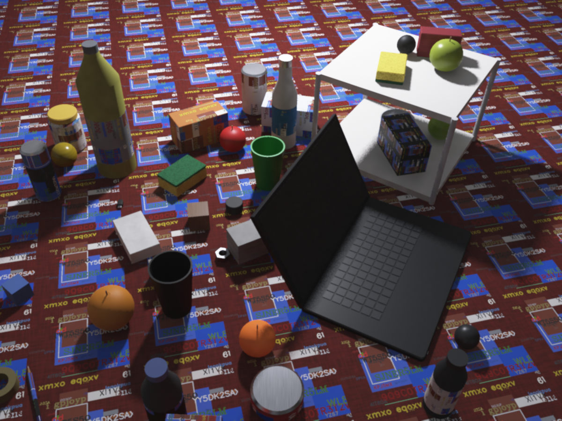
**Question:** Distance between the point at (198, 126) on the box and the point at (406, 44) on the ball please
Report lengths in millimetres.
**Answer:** about 509 mm

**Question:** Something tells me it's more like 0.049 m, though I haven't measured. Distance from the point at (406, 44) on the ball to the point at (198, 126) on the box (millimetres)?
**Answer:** about 509 mm

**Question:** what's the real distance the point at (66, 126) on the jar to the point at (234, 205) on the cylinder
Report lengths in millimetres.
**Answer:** about 442 mm

